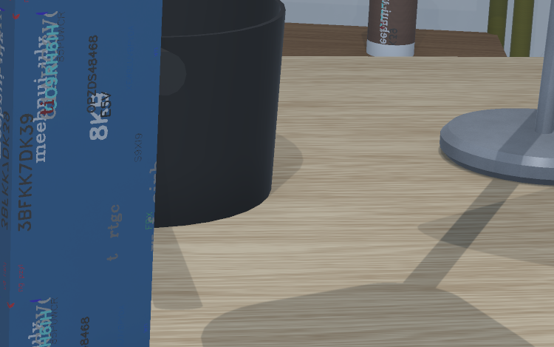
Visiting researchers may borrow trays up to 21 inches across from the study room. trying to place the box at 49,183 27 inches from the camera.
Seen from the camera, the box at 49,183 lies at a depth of 37 inches.
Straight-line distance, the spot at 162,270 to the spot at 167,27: 11 inches.
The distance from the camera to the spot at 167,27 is 56 inches.
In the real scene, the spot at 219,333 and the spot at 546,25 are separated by 110 inches, point to point.
